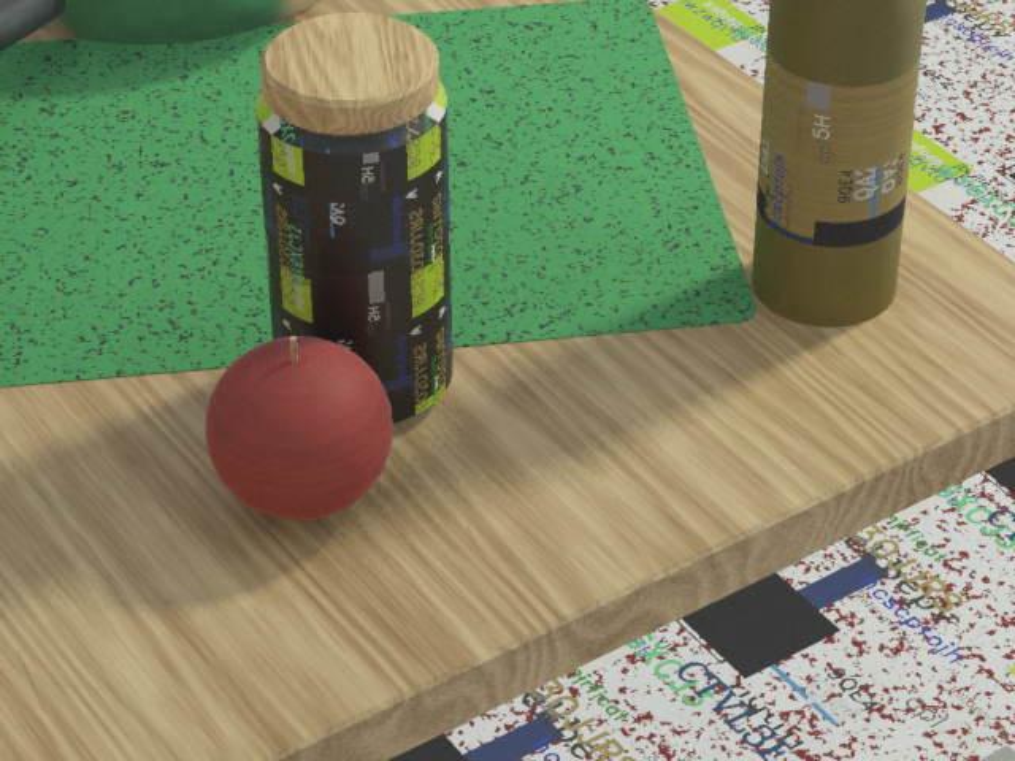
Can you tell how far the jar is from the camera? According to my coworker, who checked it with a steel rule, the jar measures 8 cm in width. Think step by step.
Real size ≈ 8.0 cm (from the question)
Edges: (264, 221), (450, 215)
Size in pixels = sqrt((450 - 264)^2 + (221 - 215)^2) = 186 px
Focal length ≈ 2700 px
Distance = focal length * real size / size in pixels = 2700 * 8.0 / 186 = 116.1 cm
